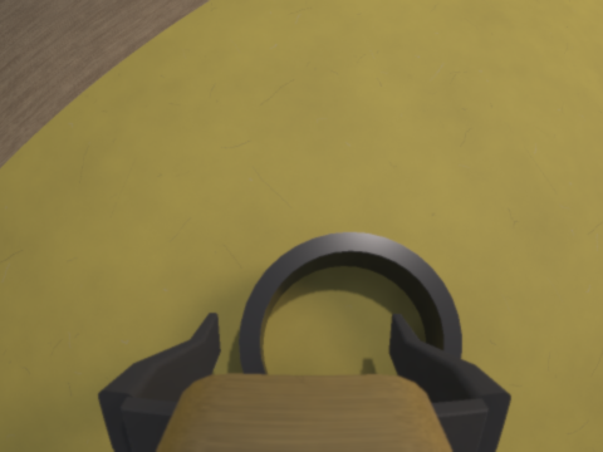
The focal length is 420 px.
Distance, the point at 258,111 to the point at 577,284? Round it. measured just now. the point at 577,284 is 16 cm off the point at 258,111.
16 cm

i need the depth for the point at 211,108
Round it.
18 cm

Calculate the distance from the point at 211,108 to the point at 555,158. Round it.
17 cm

